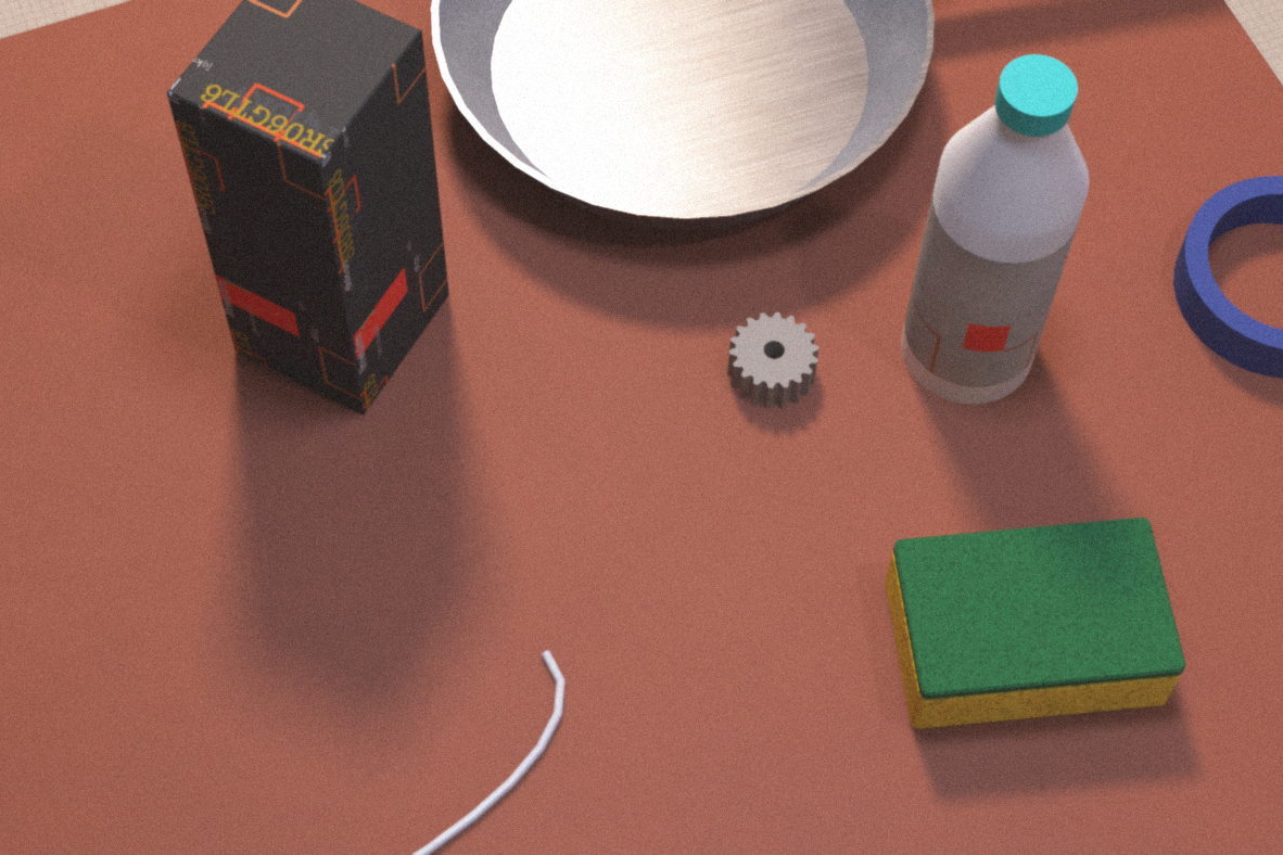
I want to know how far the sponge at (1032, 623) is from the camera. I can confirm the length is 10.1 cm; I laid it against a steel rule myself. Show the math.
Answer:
Real span ≈ 10.1 cm (your figure)
Opposite edges: (894, 635), (1172, 608)
Span in pixels = sqrt((1172 - 894)^2 + (635 - 608)^2) = 279 px
Focal length ≈ 2250 px
Depth = focal length * real span / span in pixels = 2250 * 10.1 / 279 = 81.5 cm
